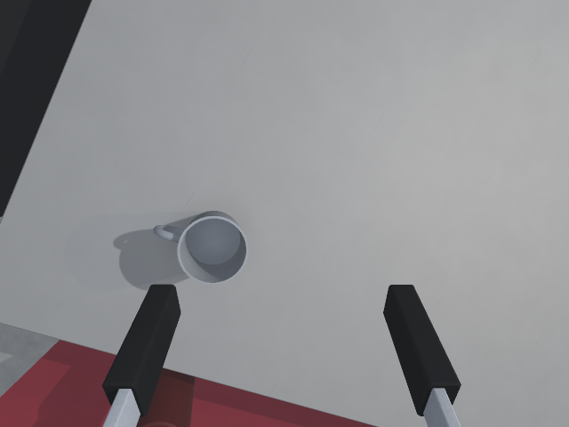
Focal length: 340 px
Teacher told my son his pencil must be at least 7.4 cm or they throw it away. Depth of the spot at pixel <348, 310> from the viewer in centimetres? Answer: 56 centimetres.
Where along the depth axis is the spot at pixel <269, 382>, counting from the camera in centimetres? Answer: 54 centimetres.
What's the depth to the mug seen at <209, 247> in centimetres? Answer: 50.3 centimetres.
